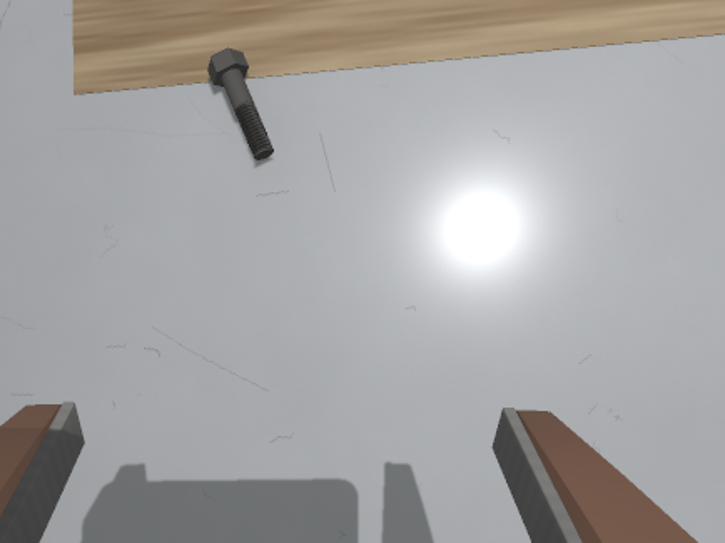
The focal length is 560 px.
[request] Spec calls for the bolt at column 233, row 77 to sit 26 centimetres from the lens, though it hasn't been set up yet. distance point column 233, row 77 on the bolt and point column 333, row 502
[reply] 15.5 centimetres.
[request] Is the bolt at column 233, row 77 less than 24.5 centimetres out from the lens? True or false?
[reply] True.
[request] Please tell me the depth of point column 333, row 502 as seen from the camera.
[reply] 19.5 centimetres.
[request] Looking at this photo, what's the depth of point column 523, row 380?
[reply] 19.8 centimetres.
